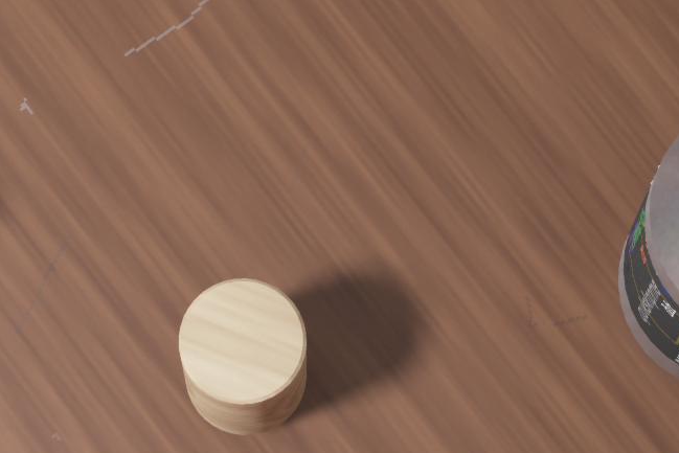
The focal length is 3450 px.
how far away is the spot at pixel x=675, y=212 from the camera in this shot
761 millimetres
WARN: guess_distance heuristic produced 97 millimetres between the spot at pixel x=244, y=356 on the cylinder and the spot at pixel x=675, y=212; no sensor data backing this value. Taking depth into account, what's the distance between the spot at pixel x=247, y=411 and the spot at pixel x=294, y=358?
19 millimetres
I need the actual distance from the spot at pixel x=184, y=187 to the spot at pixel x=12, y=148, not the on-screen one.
44 millimetres
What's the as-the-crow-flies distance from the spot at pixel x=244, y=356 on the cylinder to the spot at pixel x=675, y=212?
106 millimetres
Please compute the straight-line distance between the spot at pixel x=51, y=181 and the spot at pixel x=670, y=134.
153 millimetres
